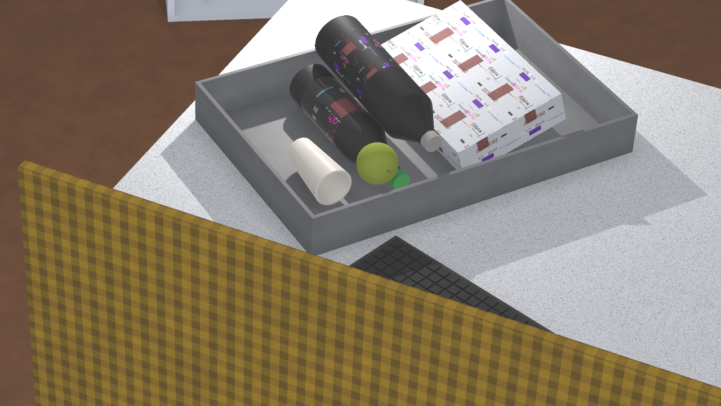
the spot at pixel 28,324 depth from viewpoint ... 4.27 m
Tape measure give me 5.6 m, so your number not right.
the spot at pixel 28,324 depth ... 5.6 m
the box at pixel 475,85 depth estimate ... 4.46 m
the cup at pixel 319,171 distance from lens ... 4.26 m
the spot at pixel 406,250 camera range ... 4.16 m
